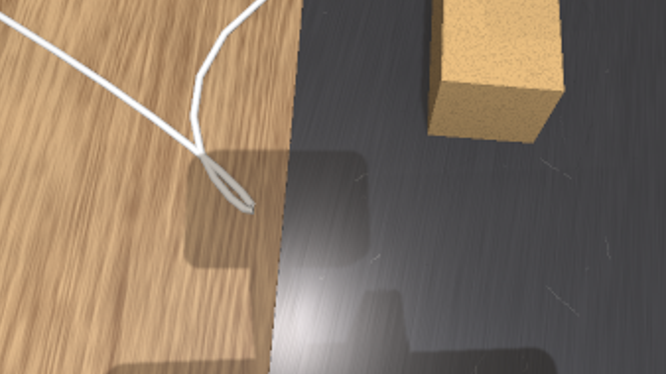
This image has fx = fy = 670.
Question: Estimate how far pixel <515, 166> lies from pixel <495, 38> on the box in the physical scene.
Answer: Around 2.7 inches.

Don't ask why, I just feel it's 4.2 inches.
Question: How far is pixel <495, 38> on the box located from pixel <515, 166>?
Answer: Roughly 2.7 inches.

